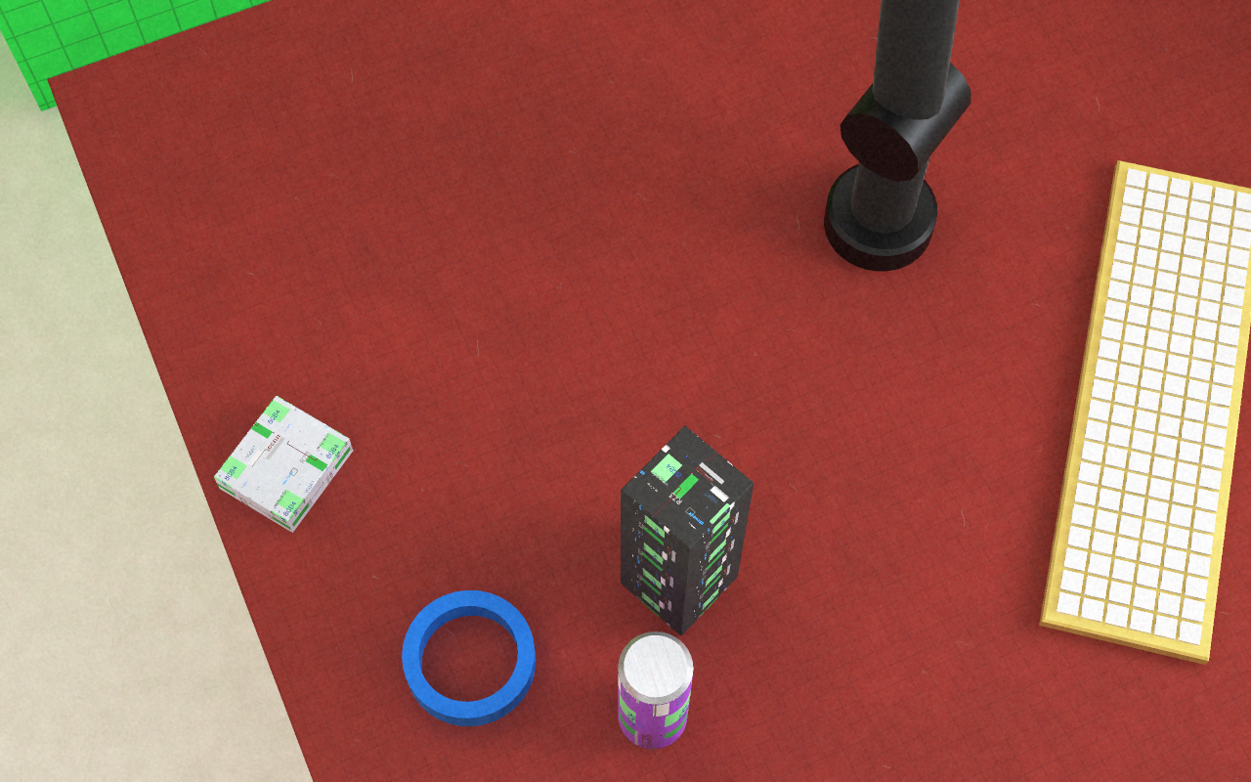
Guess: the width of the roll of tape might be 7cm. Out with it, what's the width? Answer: roughly 10cm
